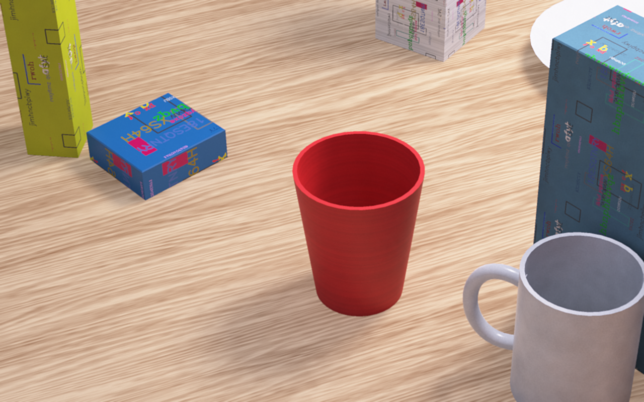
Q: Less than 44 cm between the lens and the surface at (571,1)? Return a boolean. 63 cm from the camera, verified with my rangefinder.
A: false
